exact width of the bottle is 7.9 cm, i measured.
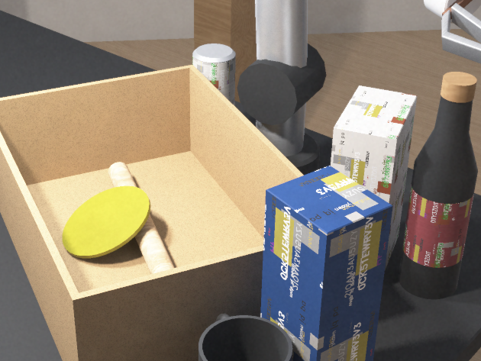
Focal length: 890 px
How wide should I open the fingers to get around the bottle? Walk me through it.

Real span = 7.9 cm (as stated)
No estimate is needed, so the answer is 7.9 cm.
